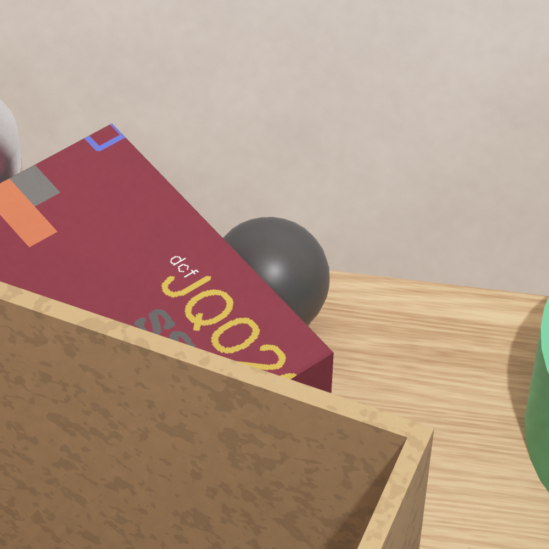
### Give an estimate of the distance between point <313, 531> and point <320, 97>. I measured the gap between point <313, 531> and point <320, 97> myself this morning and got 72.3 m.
That 72.3 m doesn't fit this picture. I'd estimate 72.3 centimeters.

